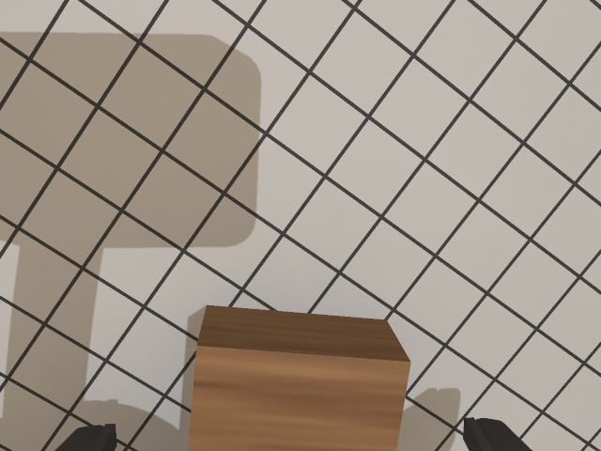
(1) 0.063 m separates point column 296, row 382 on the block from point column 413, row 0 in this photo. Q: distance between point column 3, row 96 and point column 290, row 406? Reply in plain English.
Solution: From point column 3, row 96 to point column 290, row 406 it is 0.066 m.
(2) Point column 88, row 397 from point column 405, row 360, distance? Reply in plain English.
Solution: Straight-line distance, point column 88, row 397 to point column 405, row 360: 0.057 m.
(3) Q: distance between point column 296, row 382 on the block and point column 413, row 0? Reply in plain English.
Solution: The Euclidean distance from point column 296, row 382 on the block to point column 413, row 0 measures 0.063 m.
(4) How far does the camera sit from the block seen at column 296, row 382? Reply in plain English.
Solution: The distance between the lens and the block seen at column 296, row 382 is 0.088 m.
